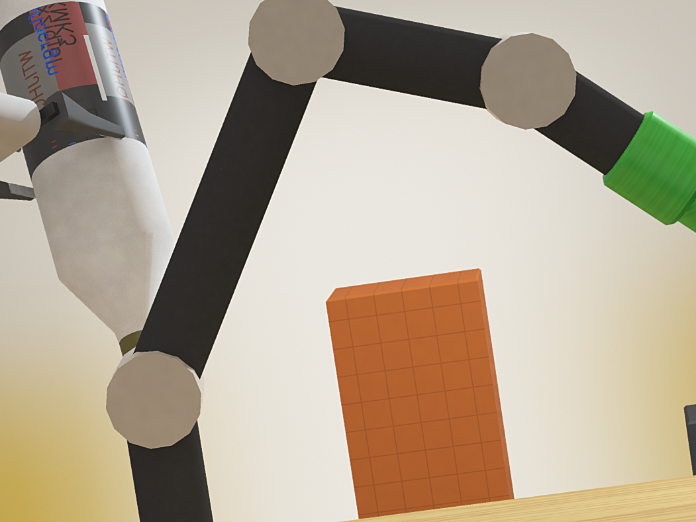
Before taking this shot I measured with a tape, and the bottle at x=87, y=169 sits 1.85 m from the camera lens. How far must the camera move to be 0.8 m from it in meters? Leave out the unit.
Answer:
1.05
